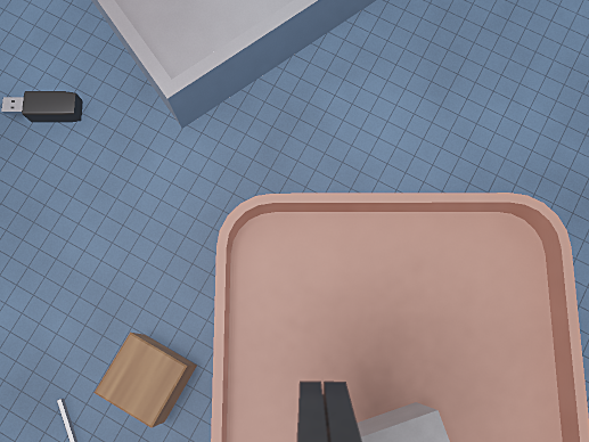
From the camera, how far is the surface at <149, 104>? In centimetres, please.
33.7 centimetres.
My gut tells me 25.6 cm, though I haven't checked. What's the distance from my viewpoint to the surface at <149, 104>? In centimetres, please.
33.7 centimetres.
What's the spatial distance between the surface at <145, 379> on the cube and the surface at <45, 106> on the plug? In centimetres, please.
15 centimetres.
